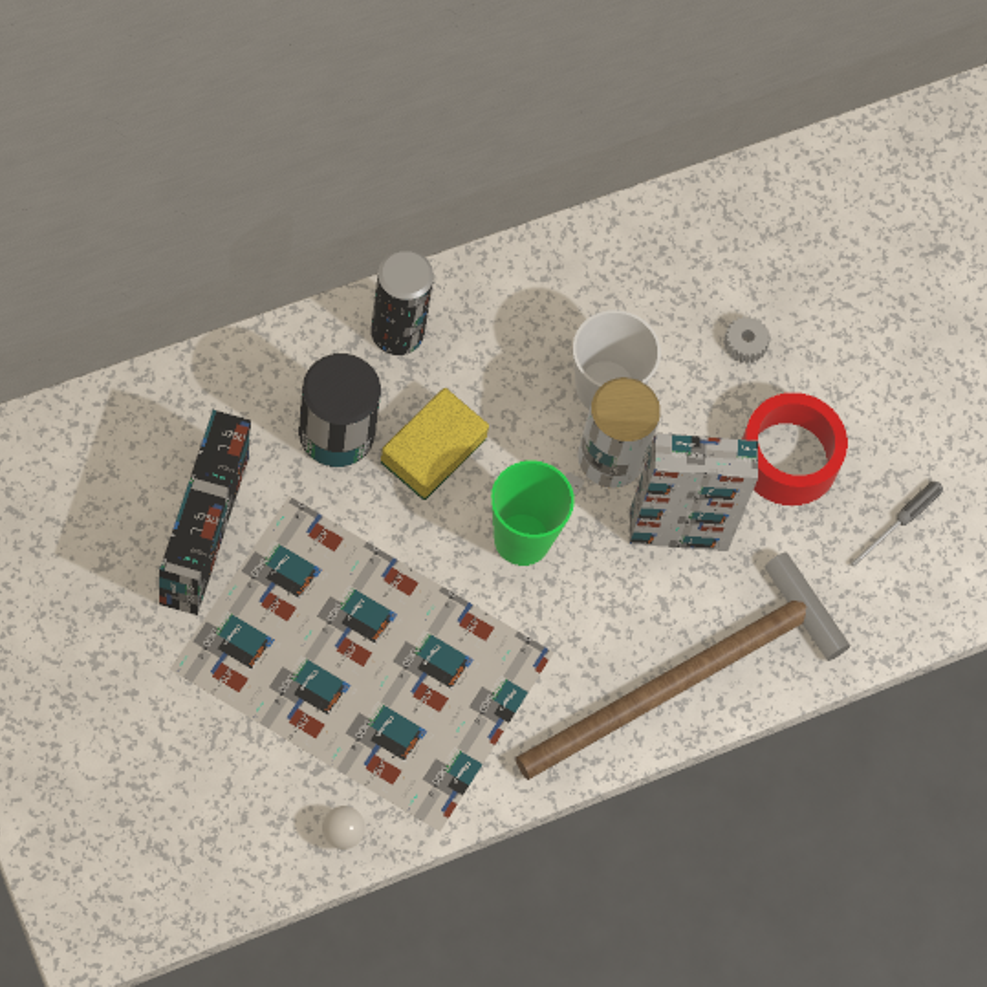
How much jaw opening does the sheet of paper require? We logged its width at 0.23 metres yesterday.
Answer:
0.23 metres
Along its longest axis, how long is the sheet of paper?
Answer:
approximately 0.33 metres
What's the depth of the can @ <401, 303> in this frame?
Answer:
approximately 3.55 metres
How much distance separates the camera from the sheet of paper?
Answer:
approximately 3.52 metres
